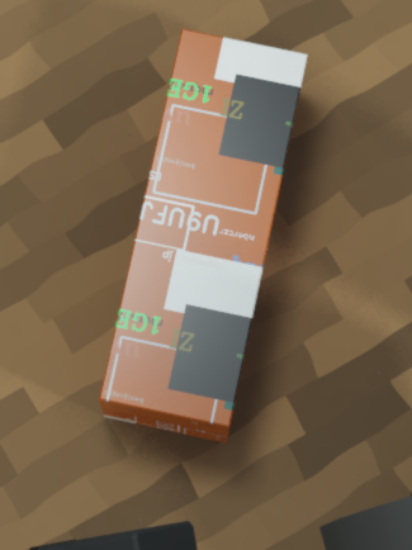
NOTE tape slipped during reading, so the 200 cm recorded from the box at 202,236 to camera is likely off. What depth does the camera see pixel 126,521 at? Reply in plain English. Estimated at 118.1 cm.
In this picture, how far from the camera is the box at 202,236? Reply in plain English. About 113 cm.
